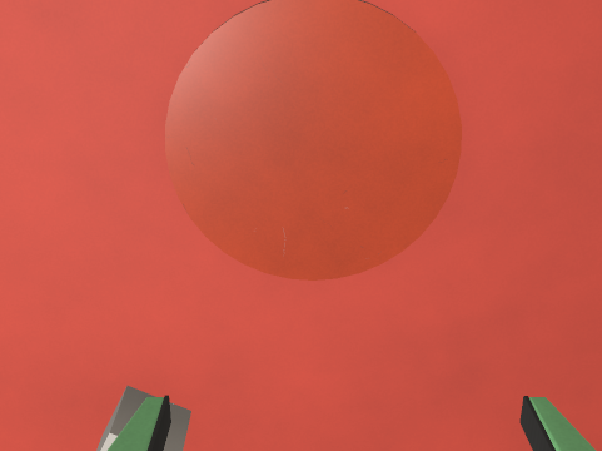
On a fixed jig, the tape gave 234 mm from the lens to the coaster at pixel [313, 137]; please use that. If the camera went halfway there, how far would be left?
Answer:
117 mm
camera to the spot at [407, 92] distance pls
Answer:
~228 mm
